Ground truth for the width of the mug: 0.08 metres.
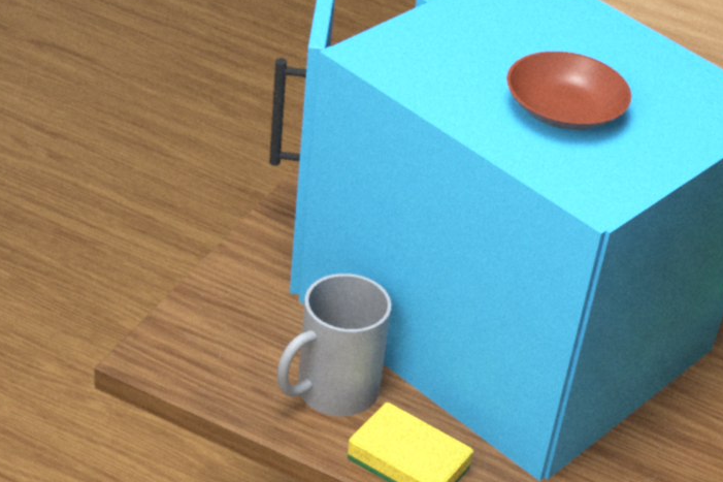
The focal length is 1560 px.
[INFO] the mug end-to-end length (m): 0.12
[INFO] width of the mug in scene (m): 0.08
